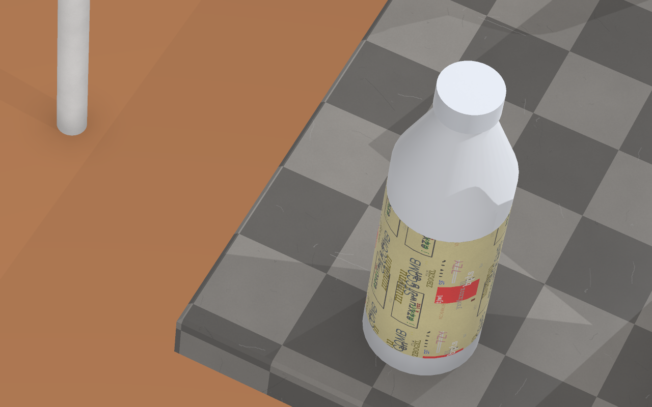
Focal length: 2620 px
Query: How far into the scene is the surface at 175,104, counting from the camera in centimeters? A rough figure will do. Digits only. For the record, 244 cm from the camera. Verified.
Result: 244
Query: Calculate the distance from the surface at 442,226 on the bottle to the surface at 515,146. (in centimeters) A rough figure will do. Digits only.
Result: 19
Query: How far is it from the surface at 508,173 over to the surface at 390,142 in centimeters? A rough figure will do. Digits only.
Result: 19
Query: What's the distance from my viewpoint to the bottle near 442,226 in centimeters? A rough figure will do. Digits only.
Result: 115
